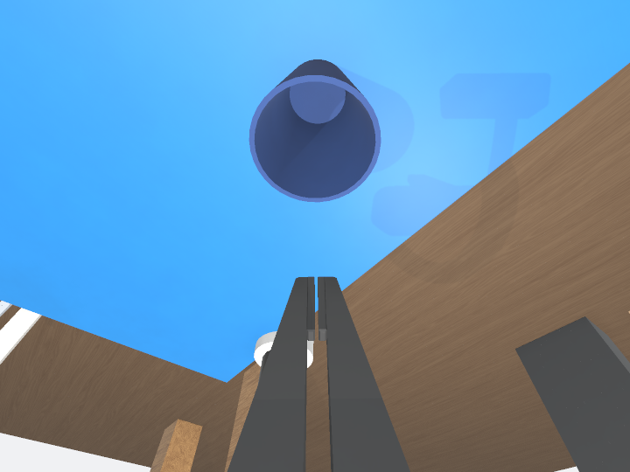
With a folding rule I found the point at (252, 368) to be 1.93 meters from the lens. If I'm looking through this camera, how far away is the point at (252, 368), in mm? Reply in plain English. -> Using the given value, 1930 mm.
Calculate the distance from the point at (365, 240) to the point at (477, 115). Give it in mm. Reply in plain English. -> I get 142 mm.
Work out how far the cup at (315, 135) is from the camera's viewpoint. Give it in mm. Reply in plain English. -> 230 mm from the camera.
